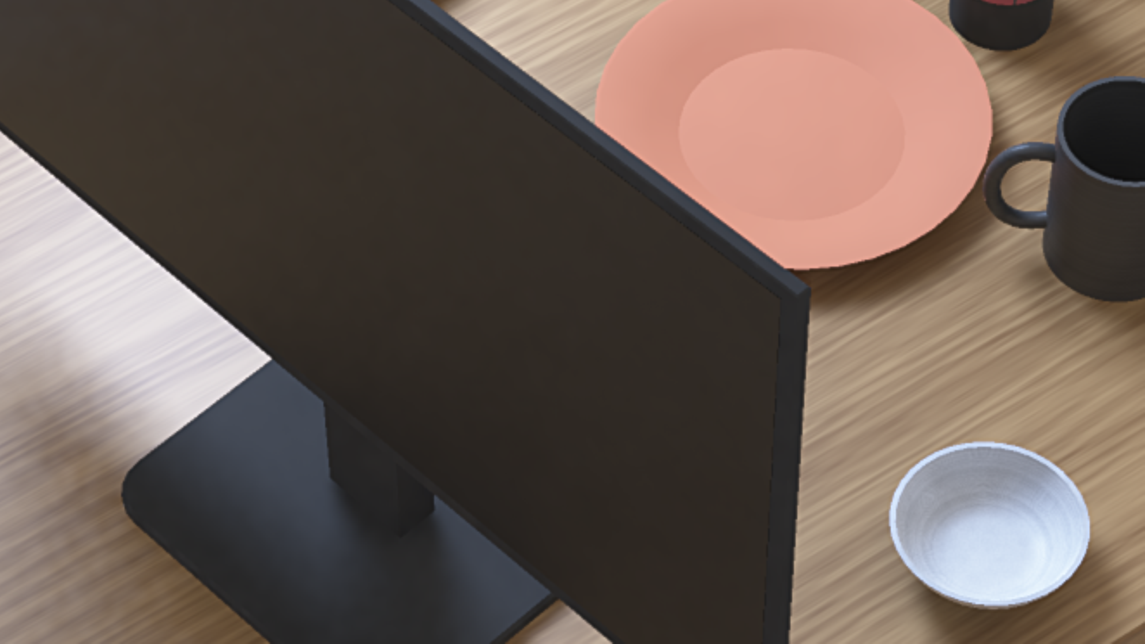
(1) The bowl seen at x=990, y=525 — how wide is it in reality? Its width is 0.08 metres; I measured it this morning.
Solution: 0.08 metres
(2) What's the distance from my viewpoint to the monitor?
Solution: approximately 1.61 metres
